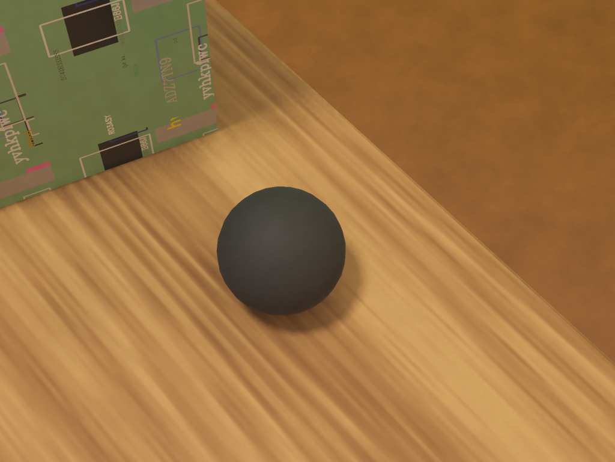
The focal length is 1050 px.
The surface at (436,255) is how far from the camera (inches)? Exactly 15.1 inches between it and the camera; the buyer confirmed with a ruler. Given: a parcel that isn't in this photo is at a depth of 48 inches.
15.1 inches.
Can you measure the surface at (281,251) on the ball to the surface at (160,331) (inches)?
2.3 inches.
